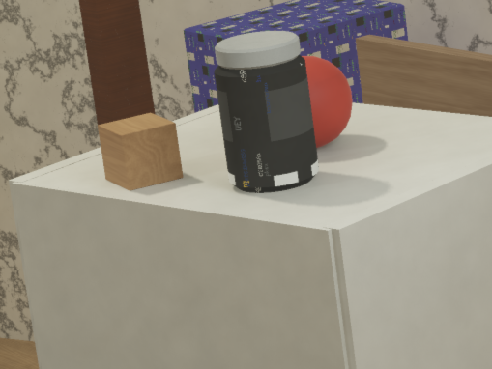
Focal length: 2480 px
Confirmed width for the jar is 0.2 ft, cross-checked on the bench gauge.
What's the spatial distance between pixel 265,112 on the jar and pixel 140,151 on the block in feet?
0.4
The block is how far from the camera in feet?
5.6
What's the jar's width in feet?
0.2
